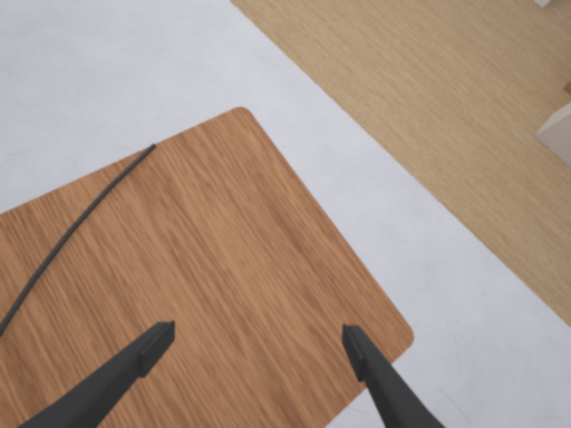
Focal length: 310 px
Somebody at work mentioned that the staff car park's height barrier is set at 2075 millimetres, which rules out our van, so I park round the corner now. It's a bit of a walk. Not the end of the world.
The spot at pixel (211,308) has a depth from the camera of 294 millimetres.
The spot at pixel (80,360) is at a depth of 263 millimetres.
